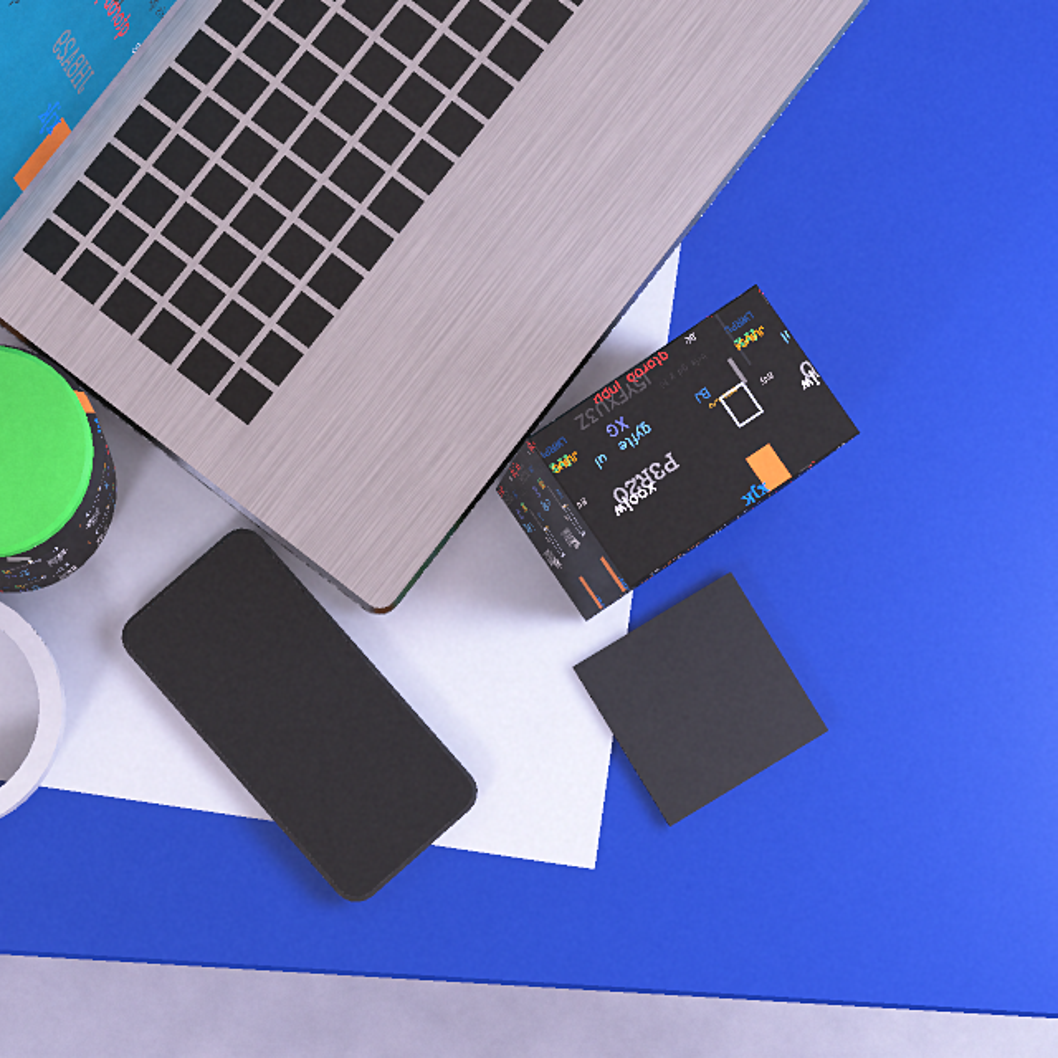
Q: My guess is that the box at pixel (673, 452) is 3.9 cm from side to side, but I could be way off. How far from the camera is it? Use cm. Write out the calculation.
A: Real span ~ 6.2 cm
Edges: (620, 376), (723, 528)
Span in the image = sqrt((723 - 620)**2 + (528 - 376)**2) = 184 px
Focal length ~ 3260 px
Distance = focal length * real span / span in the image = 3260 * 6.2 / 184 = 109.8 cm
